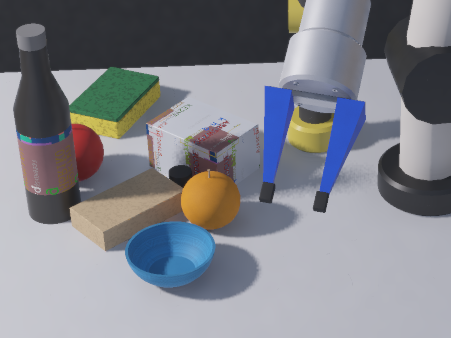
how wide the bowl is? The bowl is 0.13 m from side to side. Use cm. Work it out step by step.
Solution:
Real size = 13.0 cm (your figure)
Answer: 13.0 cm
